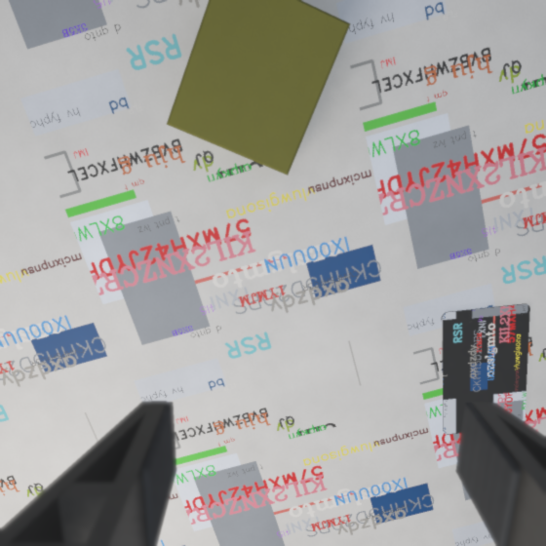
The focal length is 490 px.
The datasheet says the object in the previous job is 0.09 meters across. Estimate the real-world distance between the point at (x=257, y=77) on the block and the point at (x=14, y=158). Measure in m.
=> Roughly 0.142 meters.
